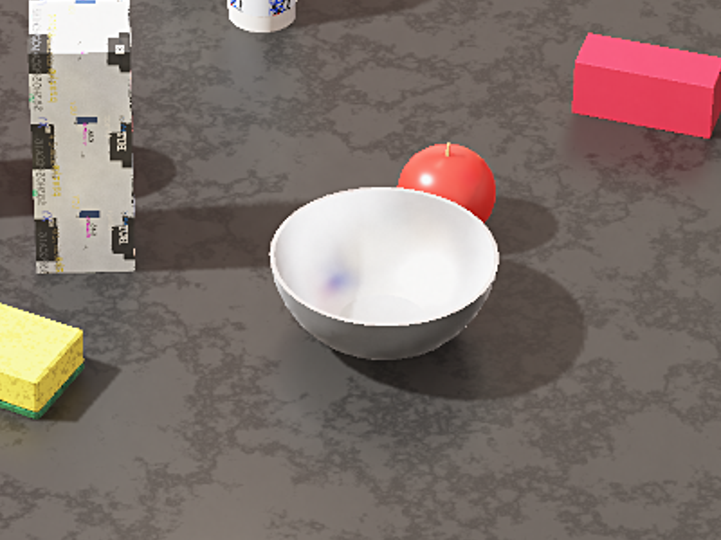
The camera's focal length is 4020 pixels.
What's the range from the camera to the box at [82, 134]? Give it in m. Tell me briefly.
Maybe 2.83 m.
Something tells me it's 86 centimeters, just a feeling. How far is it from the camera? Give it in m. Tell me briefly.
Maybe 2.83 m.
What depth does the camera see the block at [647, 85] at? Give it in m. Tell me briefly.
It's about 3.04 m away.
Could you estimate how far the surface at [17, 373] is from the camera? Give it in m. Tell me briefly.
Depth: 2.76 m.
